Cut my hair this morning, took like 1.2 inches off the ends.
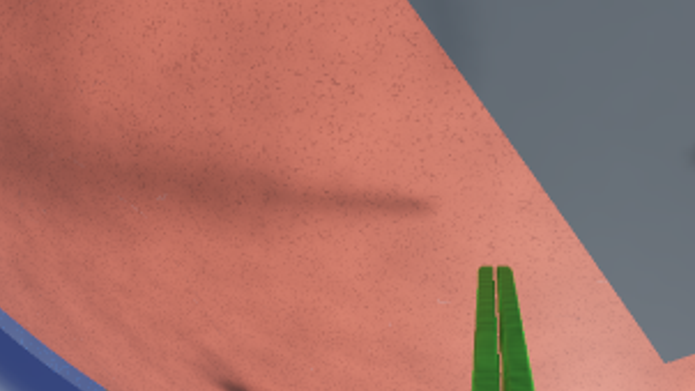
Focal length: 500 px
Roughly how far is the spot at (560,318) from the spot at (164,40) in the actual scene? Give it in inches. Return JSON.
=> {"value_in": 7.7}
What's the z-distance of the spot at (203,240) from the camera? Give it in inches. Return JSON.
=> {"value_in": 9.2}
